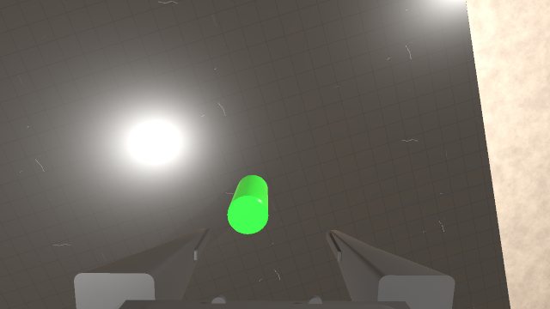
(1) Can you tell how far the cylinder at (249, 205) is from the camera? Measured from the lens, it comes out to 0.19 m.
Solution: 0.19 m.
